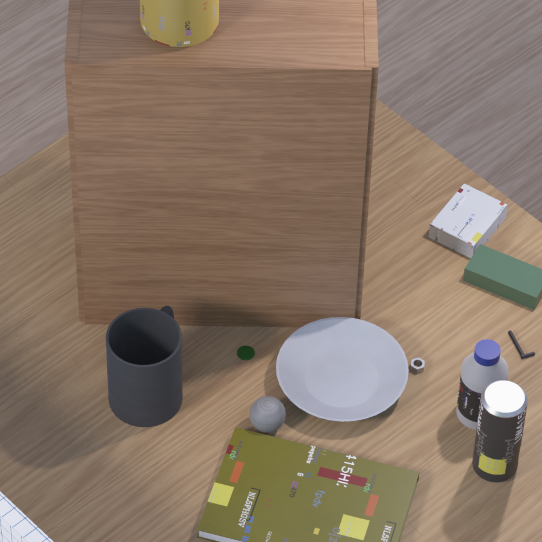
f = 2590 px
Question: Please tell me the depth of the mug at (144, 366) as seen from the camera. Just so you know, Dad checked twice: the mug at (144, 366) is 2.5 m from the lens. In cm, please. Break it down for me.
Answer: Depth = 250.0 cm (from the question)
Answer: 250.0 cm
